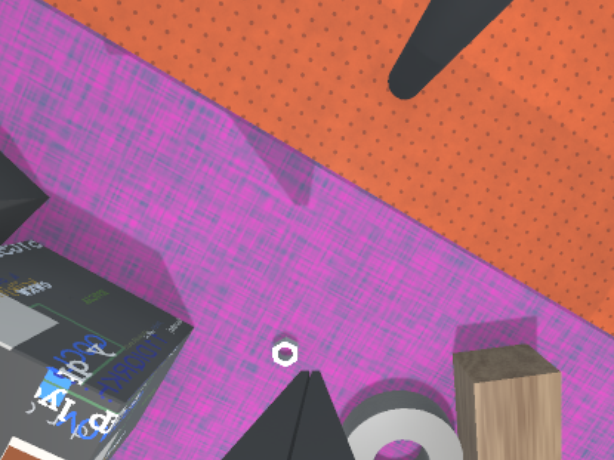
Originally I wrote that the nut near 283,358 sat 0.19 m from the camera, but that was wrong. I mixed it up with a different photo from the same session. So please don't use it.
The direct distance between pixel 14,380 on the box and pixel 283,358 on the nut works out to 0.11 m.
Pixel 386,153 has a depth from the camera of 1.08 m.
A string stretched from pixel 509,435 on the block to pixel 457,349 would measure 0.05 m.
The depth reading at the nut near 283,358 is 0.22 m.
